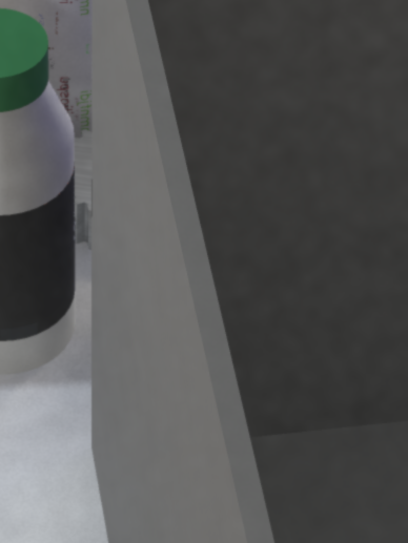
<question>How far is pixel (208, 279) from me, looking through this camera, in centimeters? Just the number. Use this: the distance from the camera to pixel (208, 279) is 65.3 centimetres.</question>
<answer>65.3</answer>
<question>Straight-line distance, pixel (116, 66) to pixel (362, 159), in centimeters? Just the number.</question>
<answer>13.4</answer>
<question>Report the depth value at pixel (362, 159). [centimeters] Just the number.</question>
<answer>87.2</answer>
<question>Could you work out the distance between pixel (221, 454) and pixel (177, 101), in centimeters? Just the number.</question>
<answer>23.7</answer>
